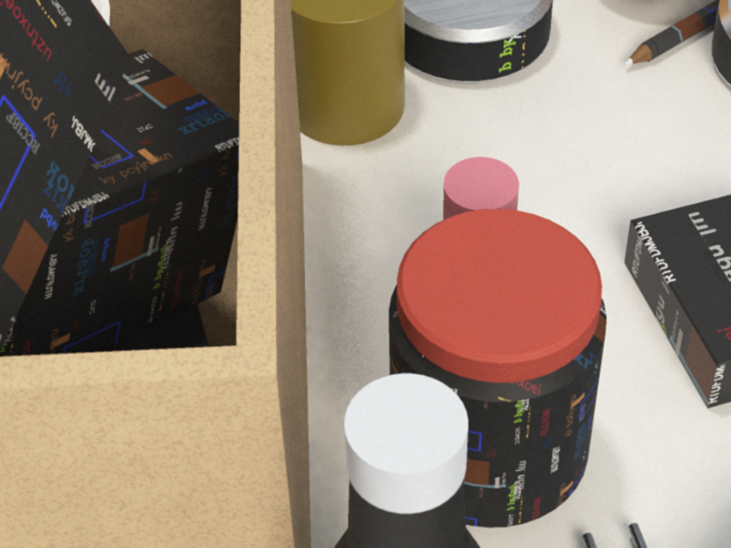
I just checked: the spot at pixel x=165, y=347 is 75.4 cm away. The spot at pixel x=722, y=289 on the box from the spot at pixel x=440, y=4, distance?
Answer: ~25.5 cm
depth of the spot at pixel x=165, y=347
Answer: 75.4 cm
